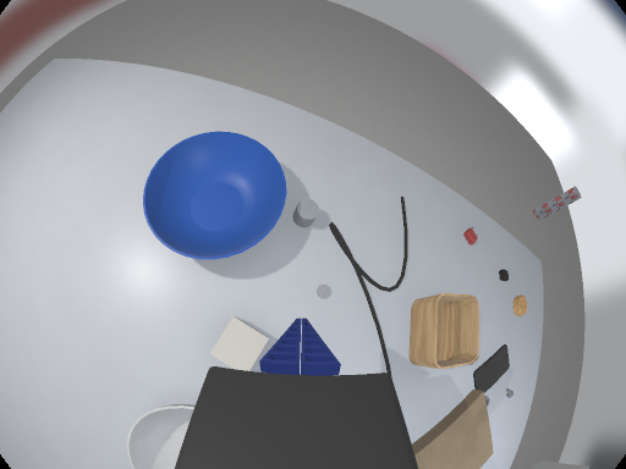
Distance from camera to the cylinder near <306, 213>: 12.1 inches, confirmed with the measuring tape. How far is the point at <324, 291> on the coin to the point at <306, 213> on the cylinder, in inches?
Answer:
4.1 inches
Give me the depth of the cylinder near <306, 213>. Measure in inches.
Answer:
12.1 inches
